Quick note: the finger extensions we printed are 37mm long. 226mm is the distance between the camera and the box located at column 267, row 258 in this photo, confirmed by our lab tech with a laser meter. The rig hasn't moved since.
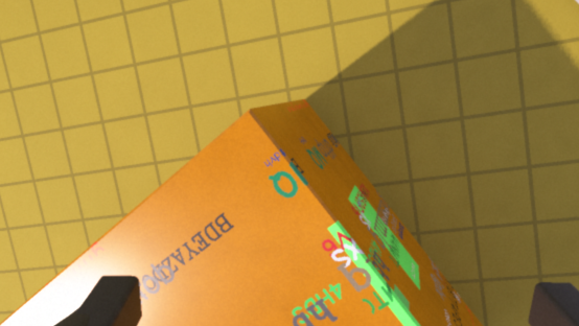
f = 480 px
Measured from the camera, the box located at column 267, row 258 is 226mm away.
